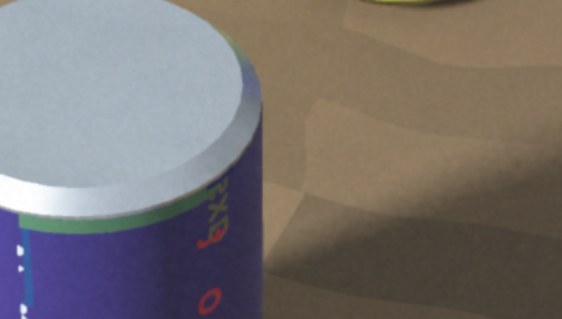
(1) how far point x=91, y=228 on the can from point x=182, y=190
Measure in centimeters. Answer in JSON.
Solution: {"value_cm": 2}
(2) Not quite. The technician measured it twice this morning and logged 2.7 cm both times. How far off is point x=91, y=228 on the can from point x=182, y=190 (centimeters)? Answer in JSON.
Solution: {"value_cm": 2.7}
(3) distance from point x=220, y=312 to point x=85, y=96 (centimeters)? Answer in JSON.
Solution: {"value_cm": 7.3}
